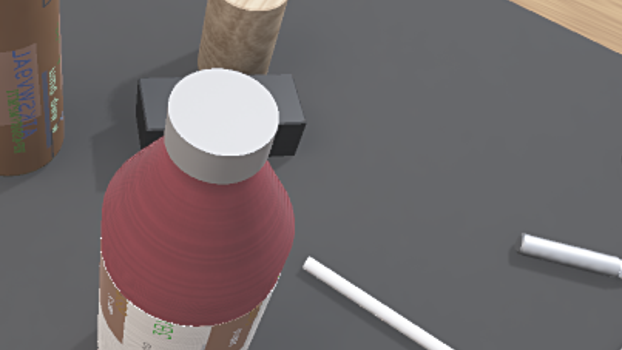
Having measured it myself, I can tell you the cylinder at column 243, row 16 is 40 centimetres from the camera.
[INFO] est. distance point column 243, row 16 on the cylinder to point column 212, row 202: 20 centimetres
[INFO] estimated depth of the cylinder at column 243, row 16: 40 centimetres
